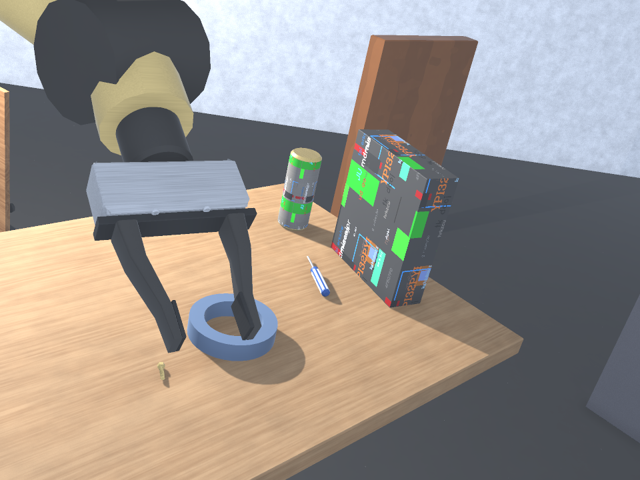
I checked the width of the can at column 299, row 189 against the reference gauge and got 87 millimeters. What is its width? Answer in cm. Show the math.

Actual span: about 8.7 cm (given)
Answer: 8.7 cm
